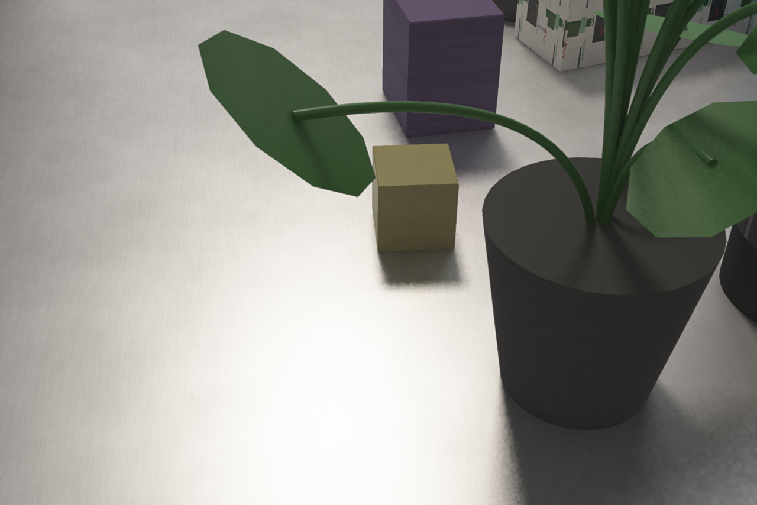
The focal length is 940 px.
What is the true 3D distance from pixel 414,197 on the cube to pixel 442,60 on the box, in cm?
13.6 centimetres
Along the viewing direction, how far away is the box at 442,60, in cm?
61.4 centimetres
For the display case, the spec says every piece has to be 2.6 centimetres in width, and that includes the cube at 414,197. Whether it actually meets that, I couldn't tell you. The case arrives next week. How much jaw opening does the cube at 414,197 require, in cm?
4.7 centimetres
